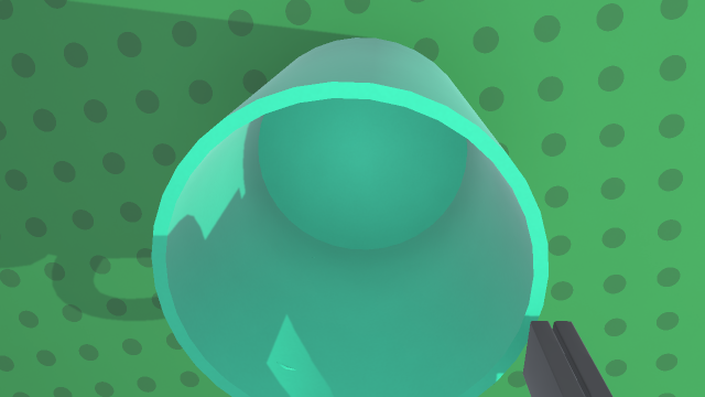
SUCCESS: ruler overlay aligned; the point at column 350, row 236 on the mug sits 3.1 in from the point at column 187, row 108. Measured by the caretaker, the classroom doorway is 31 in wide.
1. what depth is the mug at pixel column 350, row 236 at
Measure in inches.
8.5
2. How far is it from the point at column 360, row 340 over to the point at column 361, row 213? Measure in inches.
2.4
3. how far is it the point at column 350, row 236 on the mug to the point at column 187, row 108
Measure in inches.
3.1
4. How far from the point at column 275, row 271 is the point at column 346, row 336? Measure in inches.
1.3
